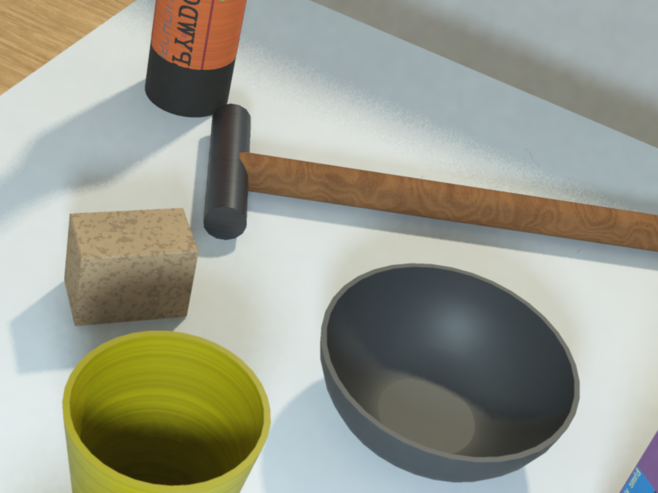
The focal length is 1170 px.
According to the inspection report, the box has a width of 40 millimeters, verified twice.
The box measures 40 millimeters across.
